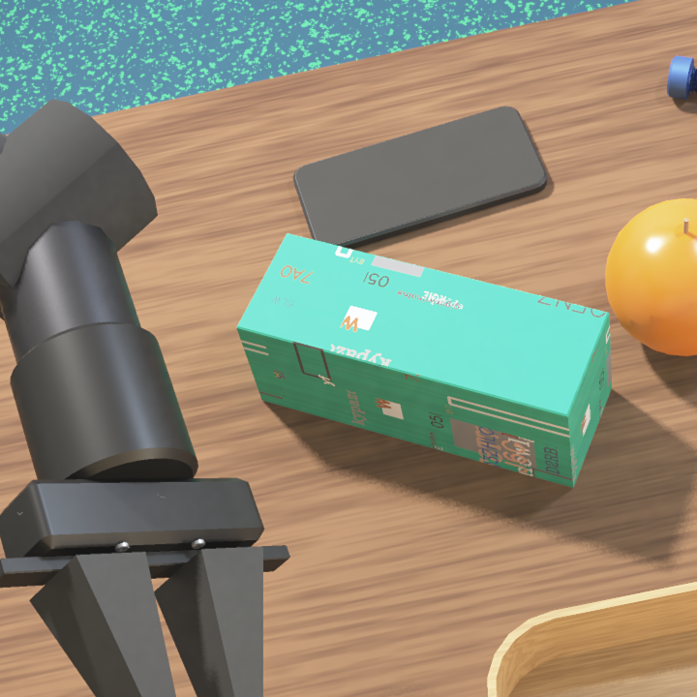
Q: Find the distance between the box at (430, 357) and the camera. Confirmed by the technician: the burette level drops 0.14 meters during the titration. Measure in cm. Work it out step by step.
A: Real span ≈ 9.3 cm
Opposite edges: (401, 439), (447, 273)
Span in the image = sqrt((447 - 401)^2 + (439 - 273)^2) = 172 px
Focal length ≈ 1670 px
Distance = focal length * real span / span in the image = 1670 * 9.3 / 172 = 90.3 cm
